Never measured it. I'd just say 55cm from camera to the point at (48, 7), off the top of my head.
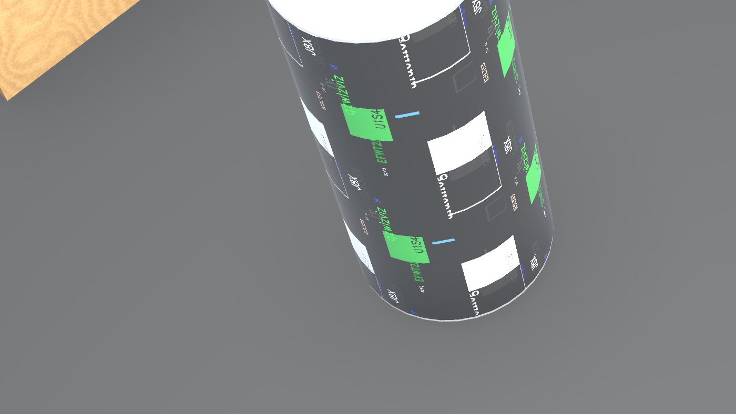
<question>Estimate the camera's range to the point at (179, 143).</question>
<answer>Approximately 62.8cm.</answer>
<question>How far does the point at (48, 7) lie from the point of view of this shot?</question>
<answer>Approximately 63.3cm.</answer>
